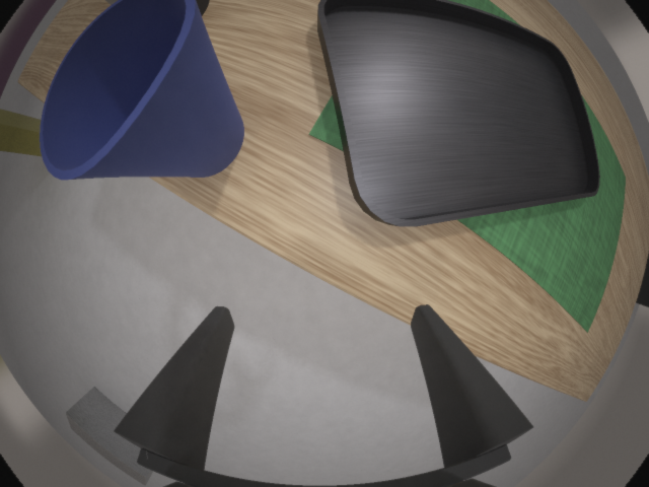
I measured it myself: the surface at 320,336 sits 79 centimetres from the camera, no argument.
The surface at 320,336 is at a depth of 79 centimetres.
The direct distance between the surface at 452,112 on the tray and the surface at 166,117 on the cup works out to 15.2 centimetres.
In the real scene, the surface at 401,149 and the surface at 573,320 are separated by 27.6 centimetres, point to point.
